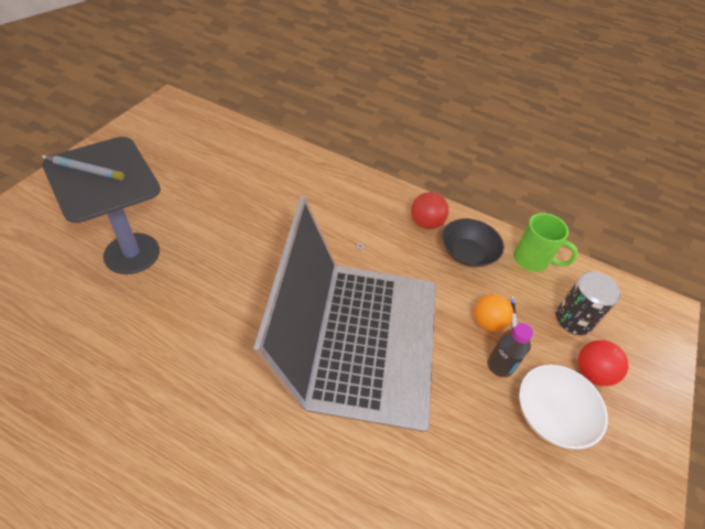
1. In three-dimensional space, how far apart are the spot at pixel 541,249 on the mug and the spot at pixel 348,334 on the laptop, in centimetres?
41.8
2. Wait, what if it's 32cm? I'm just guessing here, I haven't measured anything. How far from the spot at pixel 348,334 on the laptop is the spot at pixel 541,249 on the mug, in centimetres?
41.8
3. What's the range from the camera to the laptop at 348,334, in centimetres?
87.9
